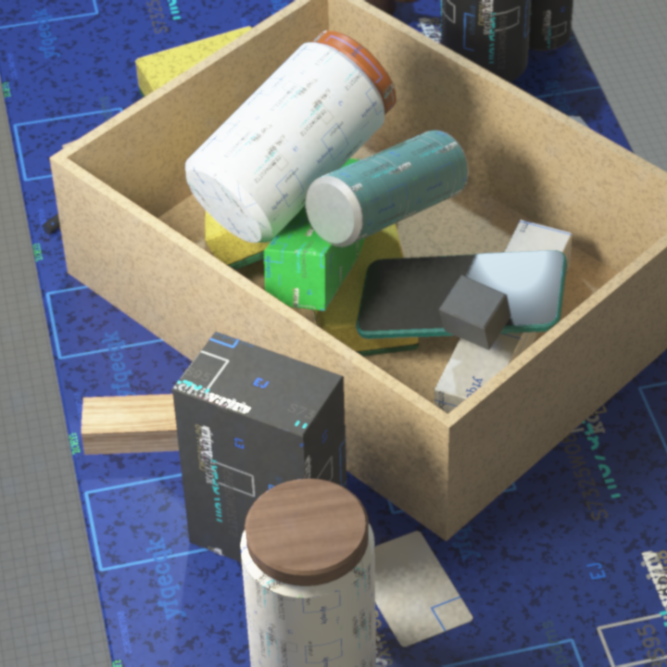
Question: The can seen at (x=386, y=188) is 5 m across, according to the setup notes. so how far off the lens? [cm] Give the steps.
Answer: 5 m can't be right, so I'll go by the picture.
Actual size ≈ 5.1 cm
Opposite edges: (373, 155), (401, 220)
Apparent size = √((401 − 373)² + (220 − 155)²) = 71 px
Focal length ≈ 2130 px
Distance = focal length × actual size / apparent size = 2130 × 5.1 / 71 = 153.0 cm
